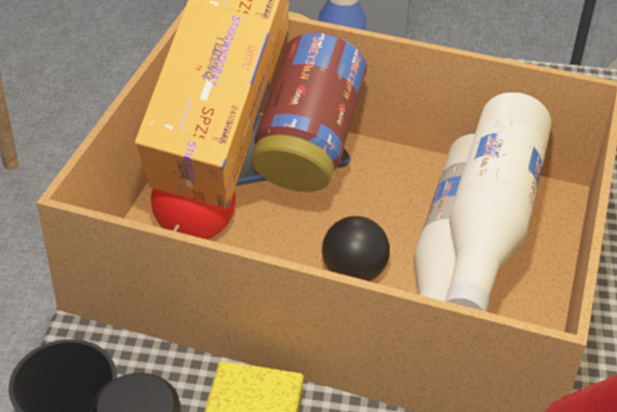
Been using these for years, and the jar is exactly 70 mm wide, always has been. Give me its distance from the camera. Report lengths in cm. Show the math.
Real size = 7.0 cm (as stated)
Edges: (269, 98), (350, 125)
Apparent size = √((350 - 269)² + (125 - 98)²) = 85 px
Focal length ≈ 1040 px
Depth = focal length × real size / apparent size = 1040 × 7.0 / 85 = 85.6 cm
